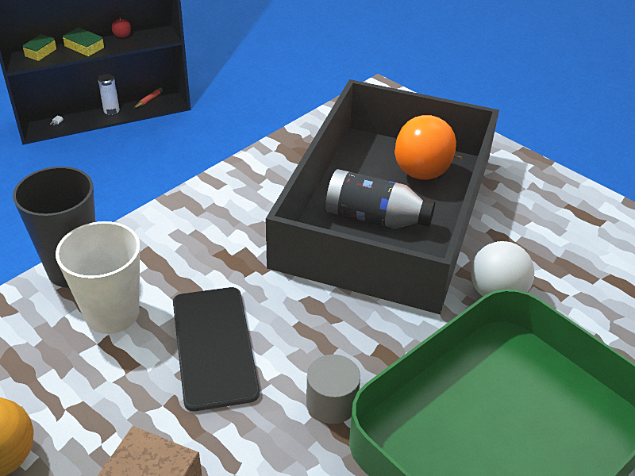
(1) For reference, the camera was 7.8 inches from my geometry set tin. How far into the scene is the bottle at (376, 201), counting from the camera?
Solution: about 36.3 inches
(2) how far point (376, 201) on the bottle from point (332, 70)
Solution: about 85.6 inches
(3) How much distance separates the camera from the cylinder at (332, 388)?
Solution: about 28.8 inches
